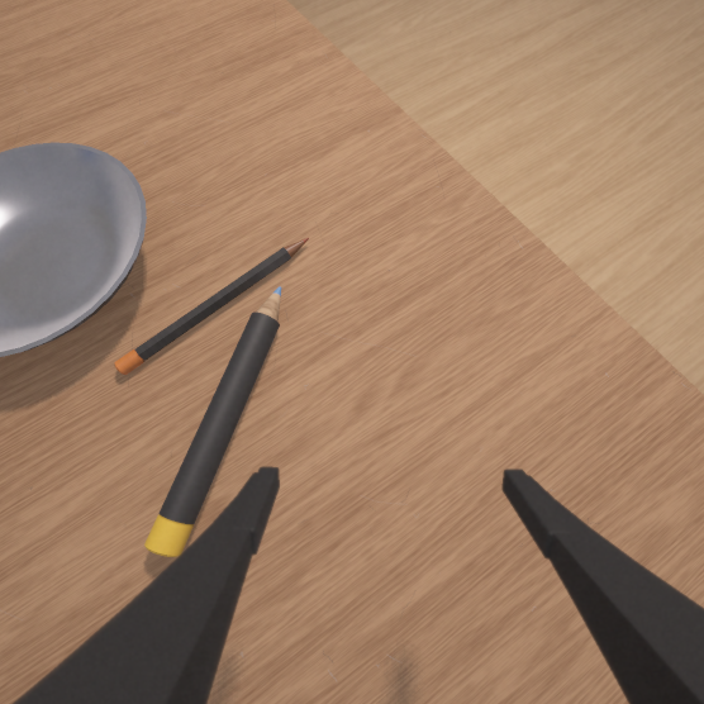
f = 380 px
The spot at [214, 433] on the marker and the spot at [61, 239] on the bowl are 18 centimeters apart.
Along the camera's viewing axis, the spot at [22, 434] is 20.8 centimeters out.
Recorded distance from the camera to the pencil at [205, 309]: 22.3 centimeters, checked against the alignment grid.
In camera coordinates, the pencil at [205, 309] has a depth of 22.3 centimeters.
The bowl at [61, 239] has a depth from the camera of 25 centimeters.
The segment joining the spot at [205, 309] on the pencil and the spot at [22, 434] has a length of 12 centimeters.
